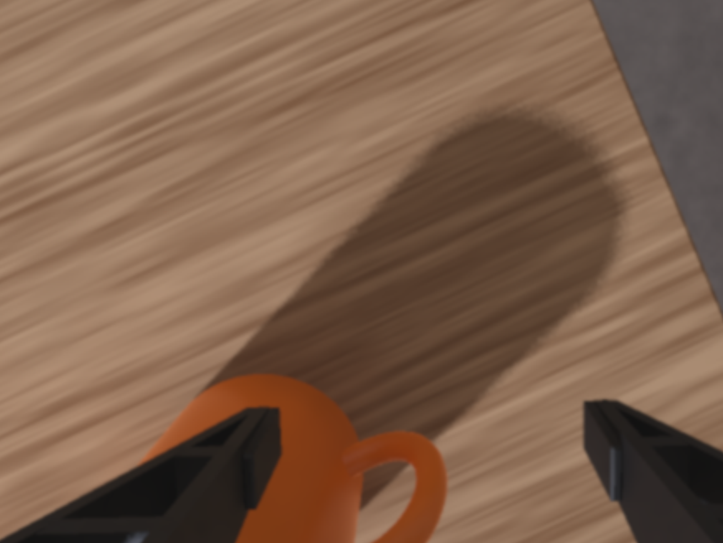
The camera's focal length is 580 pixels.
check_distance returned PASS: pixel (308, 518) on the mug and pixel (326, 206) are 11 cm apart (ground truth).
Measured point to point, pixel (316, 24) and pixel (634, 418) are 17.8 cm apart.
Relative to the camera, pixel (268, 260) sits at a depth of 23.9 cm.
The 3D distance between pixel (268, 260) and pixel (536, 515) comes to 15.7 cm.
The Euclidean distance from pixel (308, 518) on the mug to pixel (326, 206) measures 11 cm.
